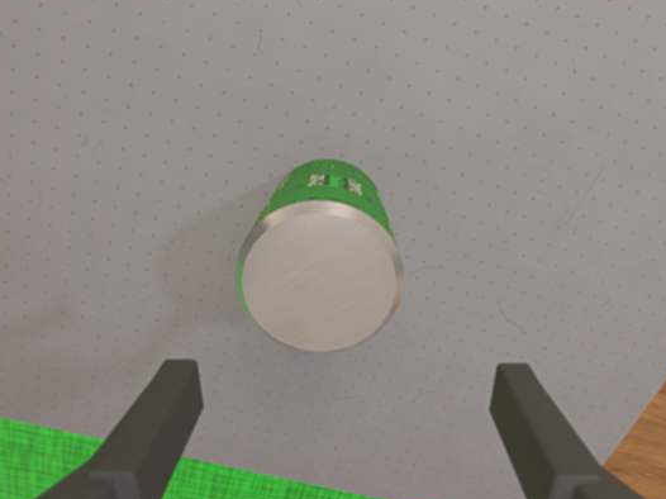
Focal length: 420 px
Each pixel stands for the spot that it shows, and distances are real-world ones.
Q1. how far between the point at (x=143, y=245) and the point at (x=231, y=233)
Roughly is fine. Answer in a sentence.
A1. Taking depth into account, the point at (x=143, y=245) and the point at (x=231, y=233) are 0.06 m apart.

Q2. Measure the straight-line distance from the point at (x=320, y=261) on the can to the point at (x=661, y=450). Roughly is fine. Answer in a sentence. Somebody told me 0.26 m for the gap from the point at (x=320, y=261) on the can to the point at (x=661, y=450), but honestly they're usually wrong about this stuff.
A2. Measured point to point, the point at (x=320, y=261) on the can and the point at (x=661, y=450) are 2.01 m apart.

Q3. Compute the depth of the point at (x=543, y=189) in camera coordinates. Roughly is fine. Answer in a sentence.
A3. The camera is separated from the point at (x=543, y=189) by 0.27 m.

